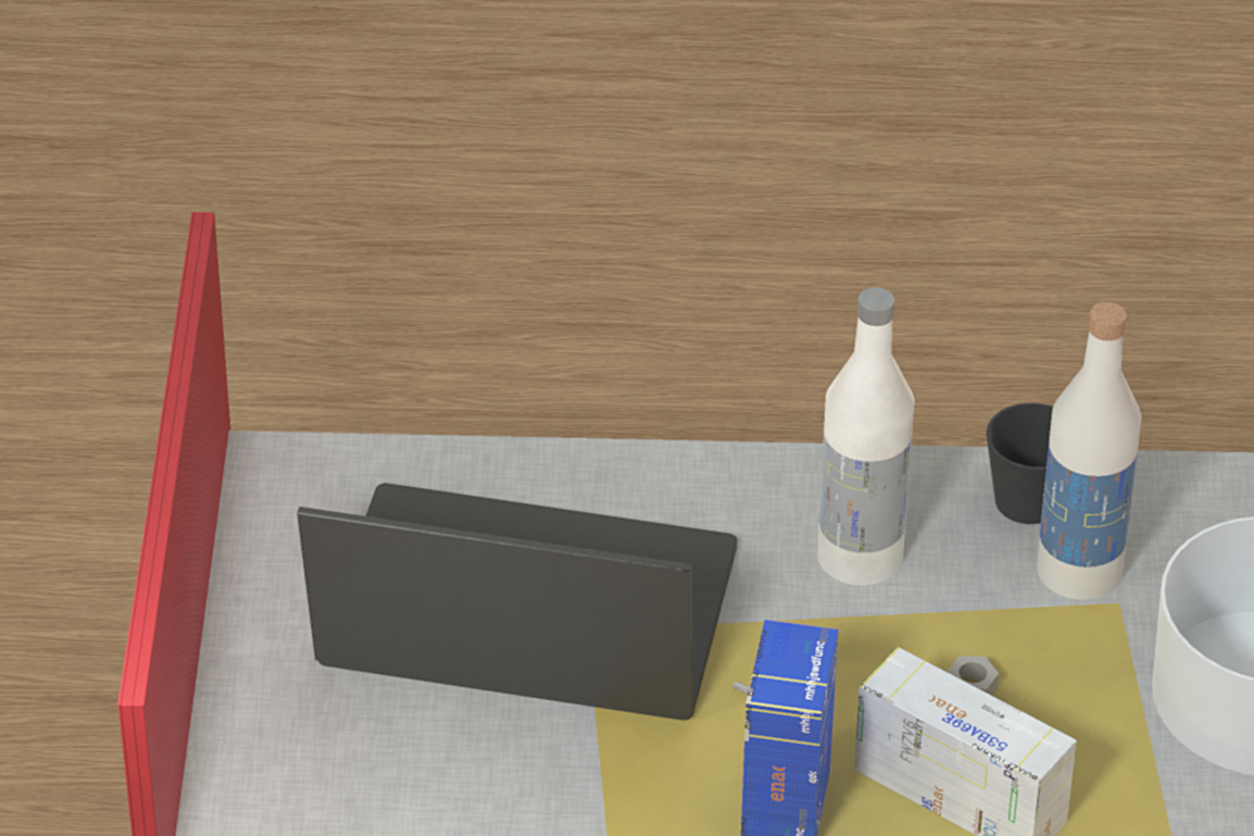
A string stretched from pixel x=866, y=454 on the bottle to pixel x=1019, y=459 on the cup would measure 0.24 meters.
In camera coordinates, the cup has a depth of 3.87 meters.
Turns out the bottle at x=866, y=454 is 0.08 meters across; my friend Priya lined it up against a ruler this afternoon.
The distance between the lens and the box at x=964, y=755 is 3.74 meters.
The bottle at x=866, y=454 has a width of 0.08 meters.
